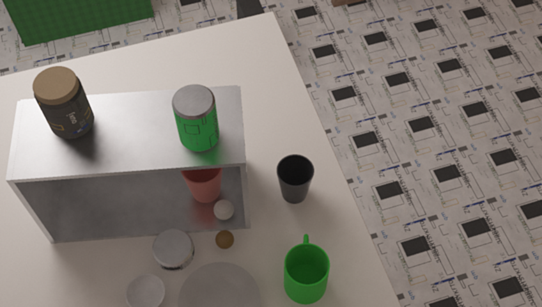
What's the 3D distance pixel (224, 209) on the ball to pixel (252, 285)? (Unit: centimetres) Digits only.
16.9
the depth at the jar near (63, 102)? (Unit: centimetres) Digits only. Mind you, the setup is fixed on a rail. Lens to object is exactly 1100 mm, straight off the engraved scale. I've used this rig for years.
110
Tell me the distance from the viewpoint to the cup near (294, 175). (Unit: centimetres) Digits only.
142.3
